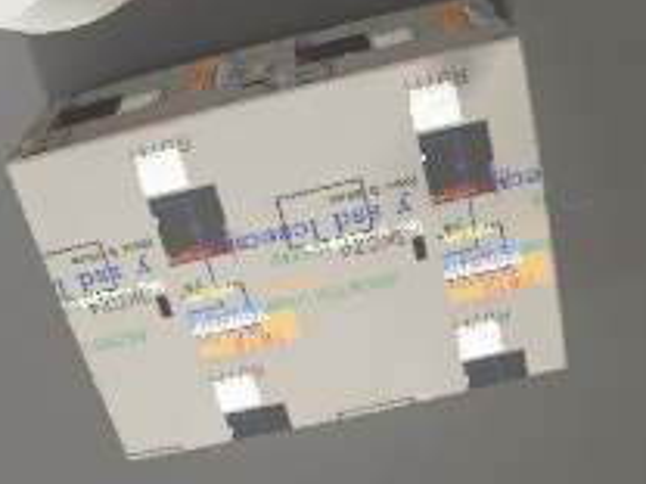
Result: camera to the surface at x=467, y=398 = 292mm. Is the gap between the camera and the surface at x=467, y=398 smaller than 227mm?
no
